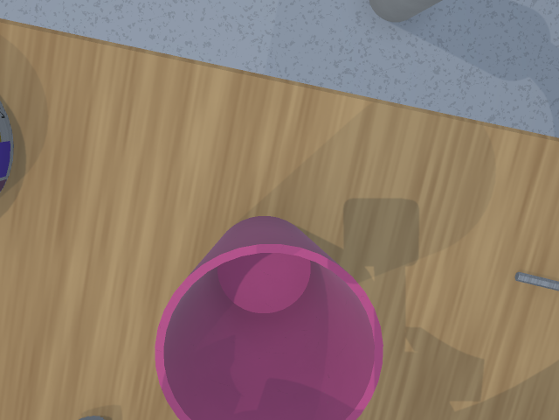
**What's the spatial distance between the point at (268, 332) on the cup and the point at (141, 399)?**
A straight line from the point at (268, 332) on the cup to the point at (141, 399) would be 3.5in long.

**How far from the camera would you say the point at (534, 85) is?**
The depth of the point at (534, 85) is 37.6in.

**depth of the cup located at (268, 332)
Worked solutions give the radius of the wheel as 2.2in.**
The cup located at (268, 332) is at a depth of 11.5in.

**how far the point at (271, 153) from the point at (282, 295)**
A straight line from the point at (271, 153) to the point at (282, 295) would be 2.9in long.

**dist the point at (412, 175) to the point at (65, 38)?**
Straight-line distance, the point at (412, 175) to the point at (65, 38): 7.4in.

